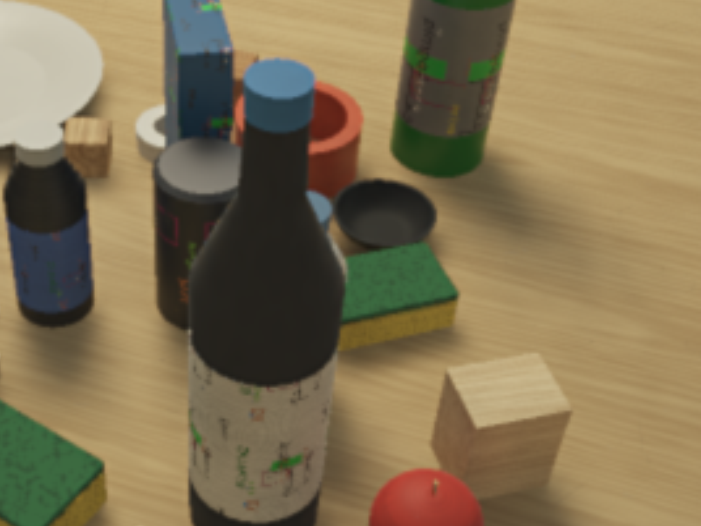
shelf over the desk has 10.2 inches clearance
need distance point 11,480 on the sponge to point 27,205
6.8 inches
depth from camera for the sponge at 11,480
25.4 inches
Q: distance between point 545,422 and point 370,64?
18.5 inches
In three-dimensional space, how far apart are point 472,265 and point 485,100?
5.1 inches
